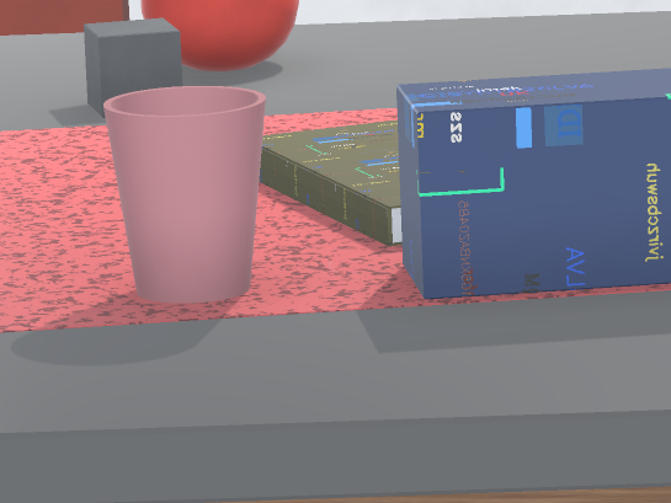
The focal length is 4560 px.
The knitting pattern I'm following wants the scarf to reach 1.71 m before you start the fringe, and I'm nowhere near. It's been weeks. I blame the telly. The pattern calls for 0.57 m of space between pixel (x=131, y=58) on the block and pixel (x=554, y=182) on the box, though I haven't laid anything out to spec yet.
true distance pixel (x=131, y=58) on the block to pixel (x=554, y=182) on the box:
0.46 m
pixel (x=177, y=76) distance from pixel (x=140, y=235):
0.42 m
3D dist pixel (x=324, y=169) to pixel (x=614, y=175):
0.22 m
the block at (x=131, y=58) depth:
2.29 m
